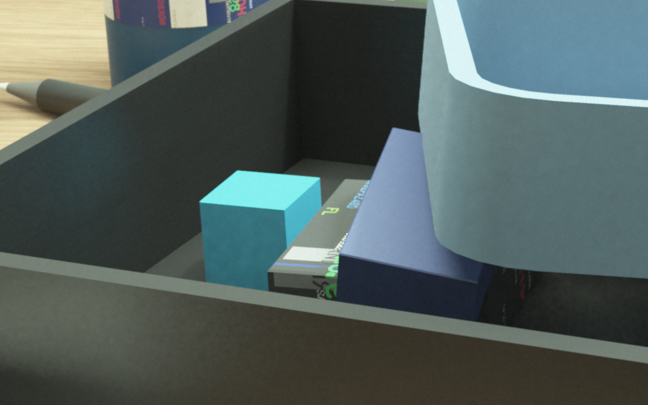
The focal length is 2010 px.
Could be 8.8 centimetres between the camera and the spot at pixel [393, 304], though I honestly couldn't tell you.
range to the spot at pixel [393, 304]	64.4 centimetres.
